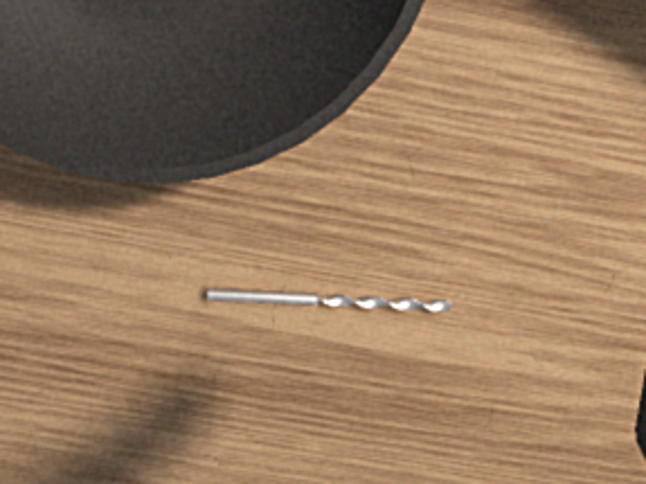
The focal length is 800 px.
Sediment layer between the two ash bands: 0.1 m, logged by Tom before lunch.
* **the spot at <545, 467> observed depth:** 0.216 m
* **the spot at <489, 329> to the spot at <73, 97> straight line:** 0.112 m
